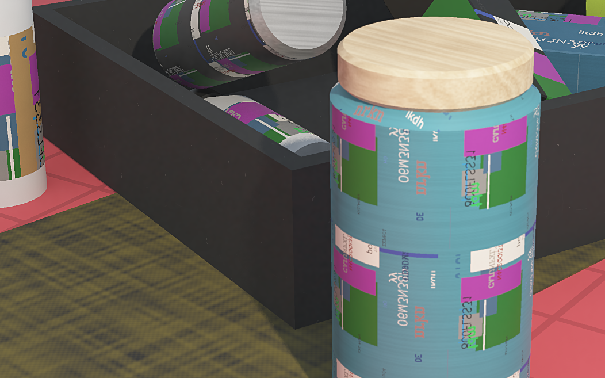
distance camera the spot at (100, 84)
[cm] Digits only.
82.9
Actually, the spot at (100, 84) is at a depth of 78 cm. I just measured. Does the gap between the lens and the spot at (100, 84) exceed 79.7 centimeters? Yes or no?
no
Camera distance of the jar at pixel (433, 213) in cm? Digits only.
52.5
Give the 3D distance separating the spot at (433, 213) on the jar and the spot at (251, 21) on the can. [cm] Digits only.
21.3
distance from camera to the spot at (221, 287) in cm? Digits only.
68.9
